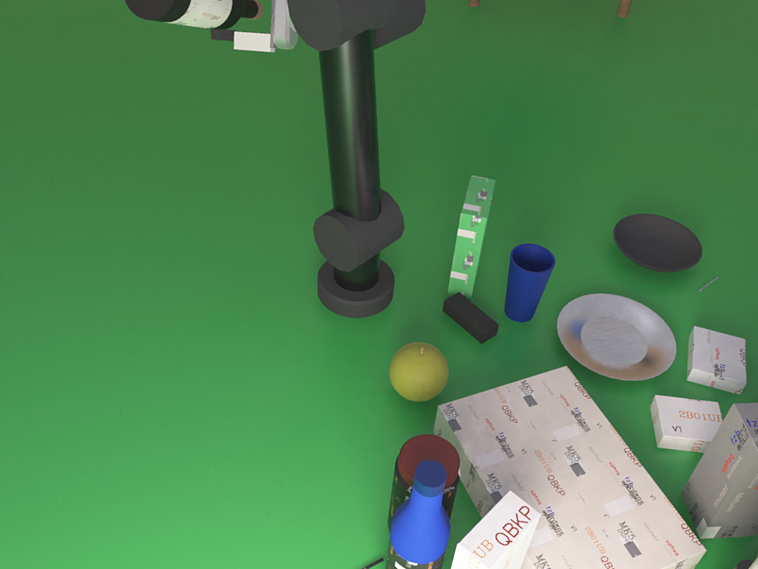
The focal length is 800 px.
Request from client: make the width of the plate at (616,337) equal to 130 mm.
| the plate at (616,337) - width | 175 mm. |
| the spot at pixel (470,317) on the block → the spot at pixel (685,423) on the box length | 327 mm. |
